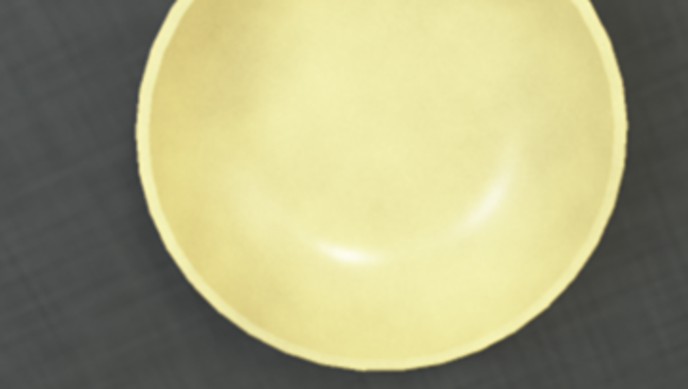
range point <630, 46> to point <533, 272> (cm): 7.1
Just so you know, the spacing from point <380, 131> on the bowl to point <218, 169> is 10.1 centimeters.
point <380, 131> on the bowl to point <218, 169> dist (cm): 10.1
